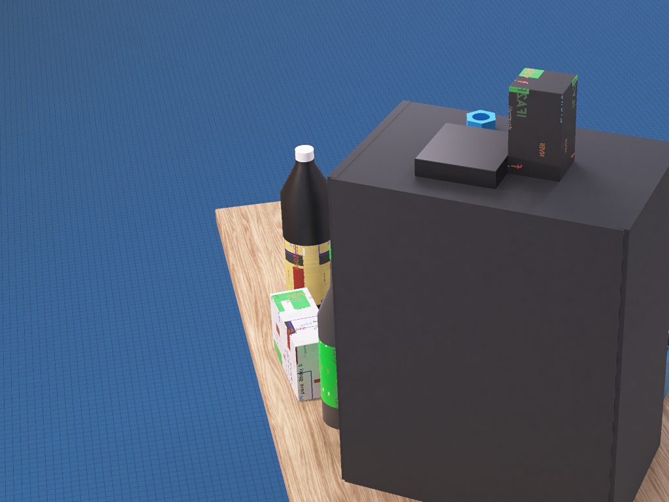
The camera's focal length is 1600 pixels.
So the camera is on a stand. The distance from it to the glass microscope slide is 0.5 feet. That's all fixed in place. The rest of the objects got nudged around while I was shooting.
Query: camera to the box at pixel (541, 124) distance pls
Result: 6.7 feet
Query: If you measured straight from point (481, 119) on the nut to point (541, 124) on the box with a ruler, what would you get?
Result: 0.6 feet
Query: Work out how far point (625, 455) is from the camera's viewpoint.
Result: 7.1 feet
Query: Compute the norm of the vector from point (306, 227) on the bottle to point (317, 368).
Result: 0.8 feet
